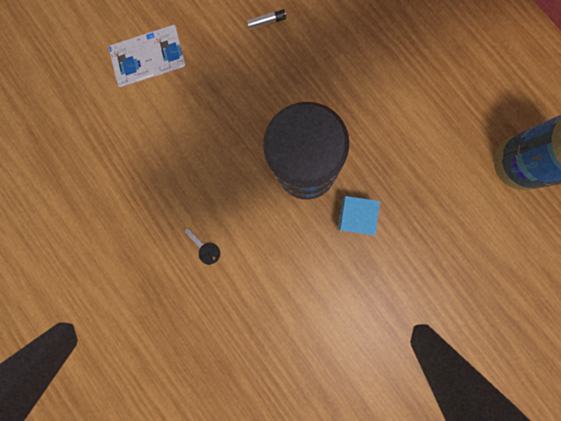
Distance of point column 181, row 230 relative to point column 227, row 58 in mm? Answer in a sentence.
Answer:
The distance from point column 227, row 58 to point column 181, row 230 is 208 millimeters.
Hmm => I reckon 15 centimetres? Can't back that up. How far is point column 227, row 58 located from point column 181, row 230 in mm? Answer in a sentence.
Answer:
Between point column 227, row 58 and point column 181, row 230, the distance is 208 millimeters.
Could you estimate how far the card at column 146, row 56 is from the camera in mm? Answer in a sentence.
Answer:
Measured from the camera, the card at column 146, row 56 is 389 millimeters away.
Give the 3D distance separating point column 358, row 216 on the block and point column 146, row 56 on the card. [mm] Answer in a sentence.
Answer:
Measured in 3D, the distance from point column 358, row 216 on the block to point column 146, row 56 on the card is 312 millimeters.
